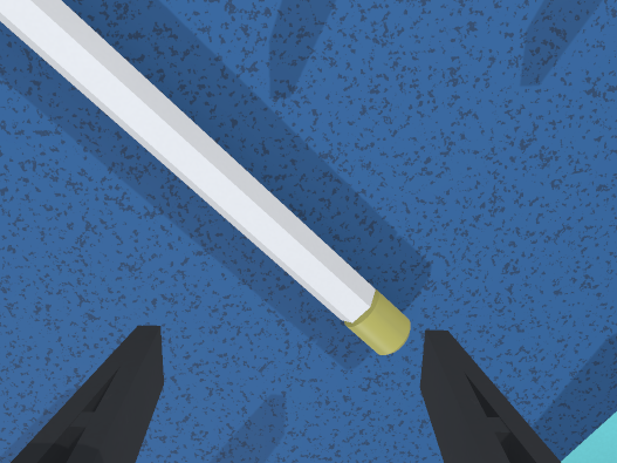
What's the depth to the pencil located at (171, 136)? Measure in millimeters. ~108 millimetres
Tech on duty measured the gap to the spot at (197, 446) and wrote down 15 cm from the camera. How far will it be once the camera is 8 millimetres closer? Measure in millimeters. 142 millimetres
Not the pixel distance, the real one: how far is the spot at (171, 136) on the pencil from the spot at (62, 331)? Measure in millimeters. ~58 millimetres
